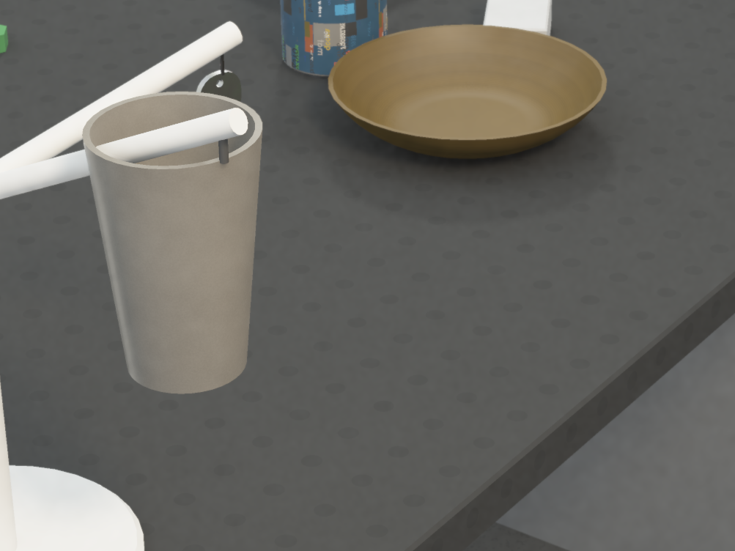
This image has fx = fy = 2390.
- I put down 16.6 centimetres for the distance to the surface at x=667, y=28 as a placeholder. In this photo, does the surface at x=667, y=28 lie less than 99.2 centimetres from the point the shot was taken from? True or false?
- False
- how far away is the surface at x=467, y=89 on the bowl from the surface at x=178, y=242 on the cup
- Around 67.6 centimetres
